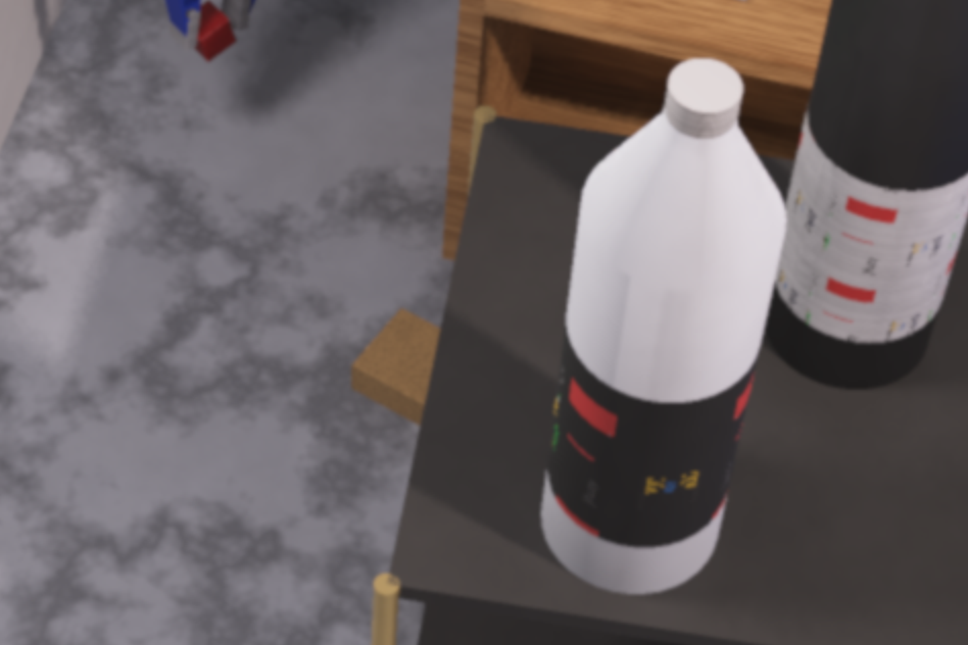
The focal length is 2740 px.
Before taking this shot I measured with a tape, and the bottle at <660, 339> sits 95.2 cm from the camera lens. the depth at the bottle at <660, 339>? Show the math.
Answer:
Distance from the camera = 95.2 cm (as stated)
So the depth is 95.2 cm.
